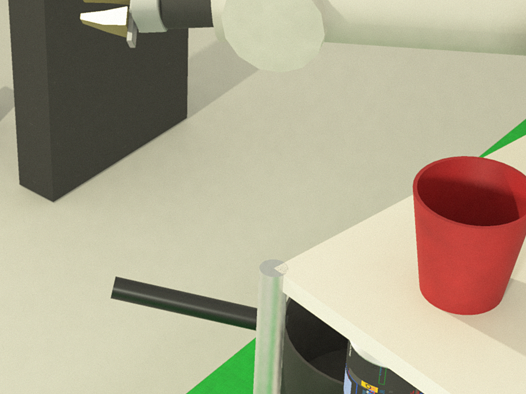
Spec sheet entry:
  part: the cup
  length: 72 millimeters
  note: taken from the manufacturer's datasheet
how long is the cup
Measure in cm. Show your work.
Physical size ≈ 7.2 cm, as given
Answer: 7.2 cm
